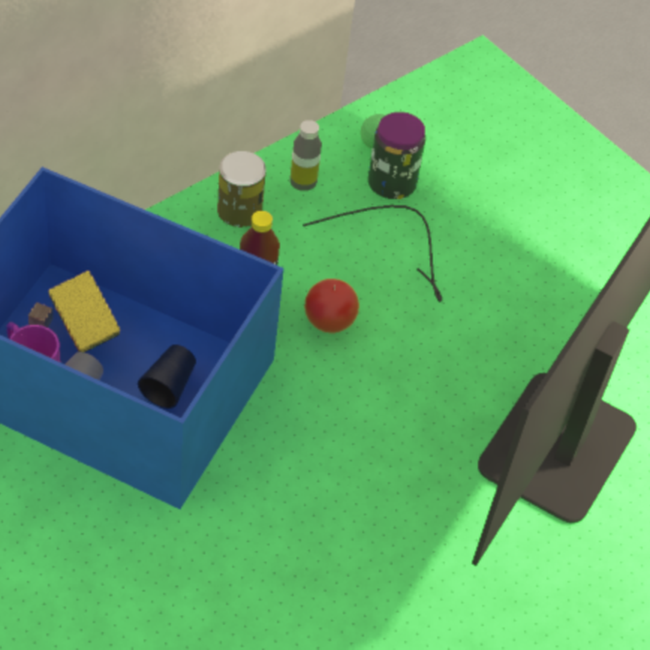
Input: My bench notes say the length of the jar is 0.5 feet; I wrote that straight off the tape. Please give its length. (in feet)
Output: 0.5 feet
